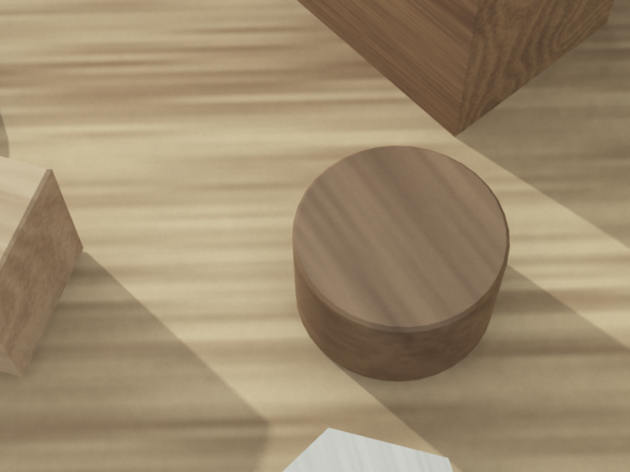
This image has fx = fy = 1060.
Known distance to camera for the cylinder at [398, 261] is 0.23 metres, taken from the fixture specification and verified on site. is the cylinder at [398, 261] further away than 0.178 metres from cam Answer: Yes.
